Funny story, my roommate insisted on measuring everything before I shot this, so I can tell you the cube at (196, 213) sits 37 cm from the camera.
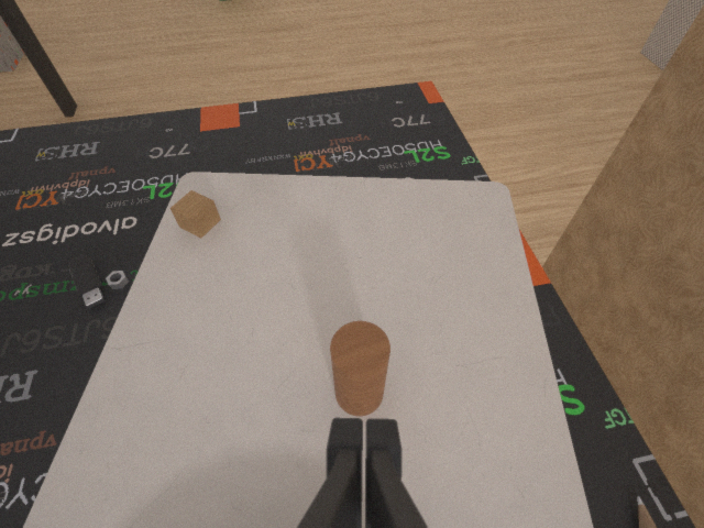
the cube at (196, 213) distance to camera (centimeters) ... 37
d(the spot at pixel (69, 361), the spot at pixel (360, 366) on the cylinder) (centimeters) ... 24
